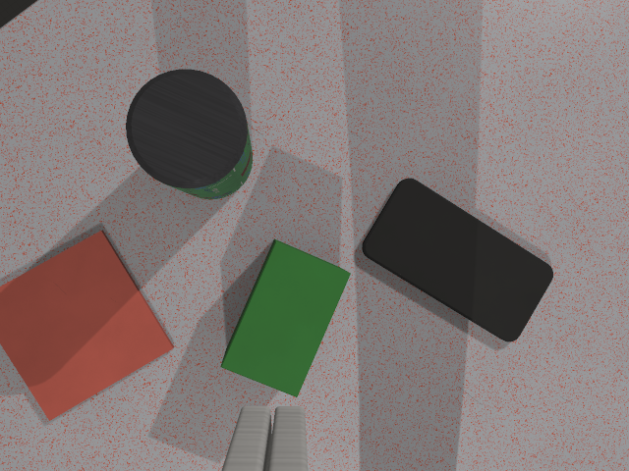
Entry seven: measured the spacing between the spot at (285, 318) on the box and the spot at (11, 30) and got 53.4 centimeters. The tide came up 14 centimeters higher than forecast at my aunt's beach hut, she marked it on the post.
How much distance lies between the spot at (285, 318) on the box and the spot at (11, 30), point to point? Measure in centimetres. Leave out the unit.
53.4
